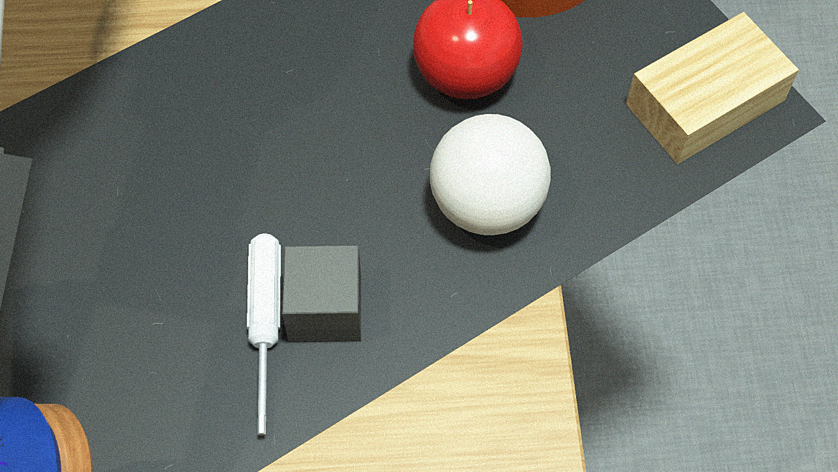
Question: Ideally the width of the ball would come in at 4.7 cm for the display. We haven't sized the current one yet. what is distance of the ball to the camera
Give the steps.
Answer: Real size ≈ 6.5 cm
Edges: (430, 174), (550, 174)
Size in the image = 550 - 430 = 120 px
Focal length ≈ 1260 px
Depth = focal length * real size / size in the image = 1260 * 6.5 / 120 = 68.2 cm
